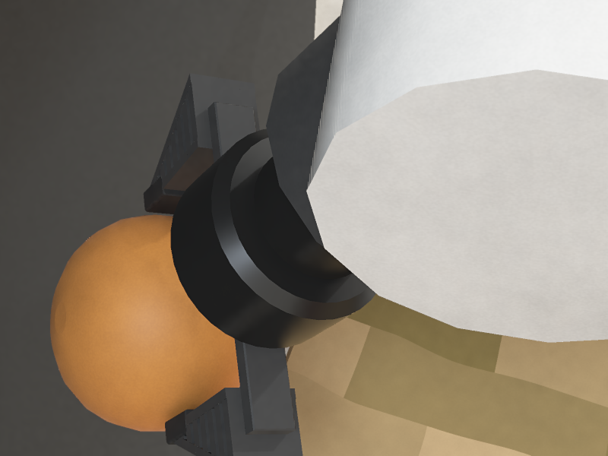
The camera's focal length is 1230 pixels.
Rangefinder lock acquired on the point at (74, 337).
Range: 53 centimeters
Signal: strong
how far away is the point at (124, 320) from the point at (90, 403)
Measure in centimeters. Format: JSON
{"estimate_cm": 4.8}

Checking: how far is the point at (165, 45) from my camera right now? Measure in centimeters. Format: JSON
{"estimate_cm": 85.8}

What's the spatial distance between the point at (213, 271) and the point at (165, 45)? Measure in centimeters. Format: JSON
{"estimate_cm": 43.2}

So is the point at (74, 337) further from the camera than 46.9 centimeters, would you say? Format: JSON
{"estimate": true}

